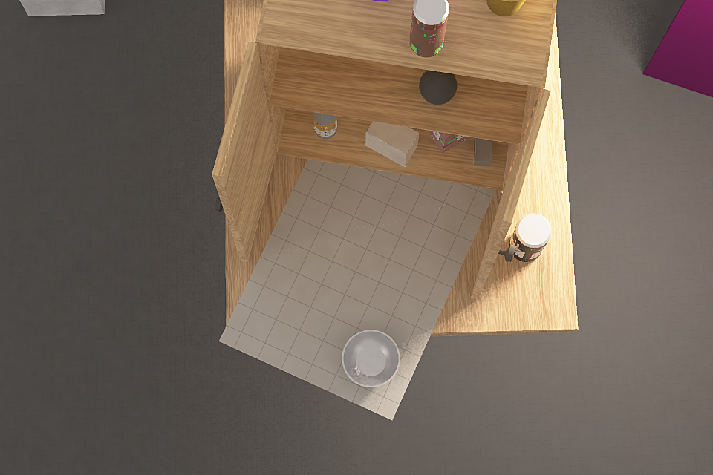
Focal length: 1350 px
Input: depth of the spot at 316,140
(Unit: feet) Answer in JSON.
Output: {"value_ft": 8.7}
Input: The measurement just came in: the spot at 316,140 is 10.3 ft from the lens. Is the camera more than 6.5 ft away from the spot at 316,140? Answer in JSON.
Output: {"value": true}
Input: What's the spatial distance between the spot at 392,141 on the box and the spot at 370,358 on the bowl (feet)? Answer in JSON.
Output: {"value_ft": 1.6}
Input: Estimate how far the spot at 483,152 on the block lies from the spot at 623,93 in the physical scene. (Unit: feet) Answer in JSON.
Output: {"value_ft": 4.1}
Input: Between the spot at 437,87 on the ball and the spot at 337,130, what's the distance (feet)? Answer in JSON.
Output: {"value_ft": 1.5}
